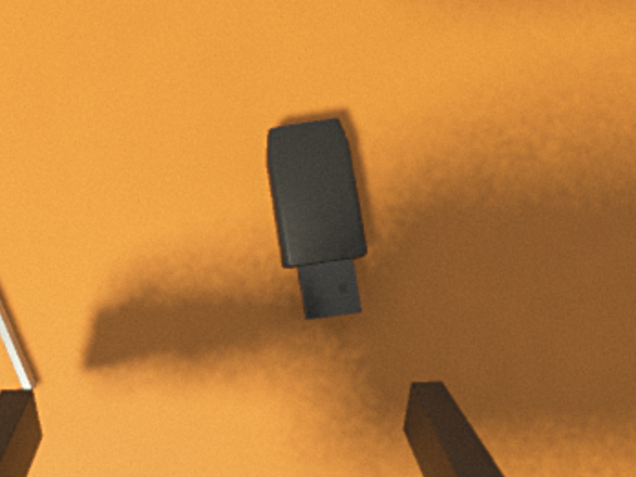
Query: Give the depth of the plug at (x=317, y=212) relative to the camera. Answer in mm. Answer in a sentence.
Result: The camera sees the plug at (x=317, y=212) at a depth of 121 millimeters.
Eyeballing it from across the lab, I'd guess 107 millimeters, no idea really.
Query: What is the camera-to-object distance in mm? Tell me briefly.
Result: The plug at (x=317, y=212) sits 121 millimeters from the camera.
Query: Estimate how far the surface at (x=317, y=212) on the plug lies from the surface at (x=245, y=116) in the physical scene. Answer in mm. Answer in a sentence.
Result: The segment joining the surface at (x=317, y=212) on the plug and the surface at (x=245, y=116) has a length of 30 millimeters.
